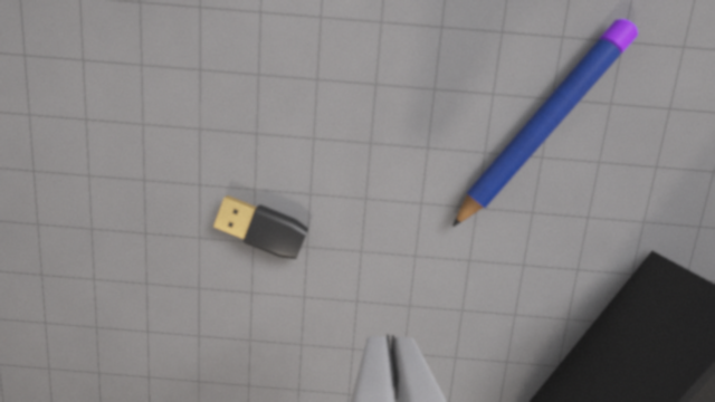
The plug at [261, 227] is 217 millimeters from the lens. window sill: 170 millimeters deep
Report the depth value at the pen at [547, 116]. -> That's 202 millimeters.
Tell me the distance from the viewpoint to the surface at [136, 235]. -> The depth is 230 millimeters.
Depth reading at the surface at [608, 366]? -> The depth is 209 millimeters.
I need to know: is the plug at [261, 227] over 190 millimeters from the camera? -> yes
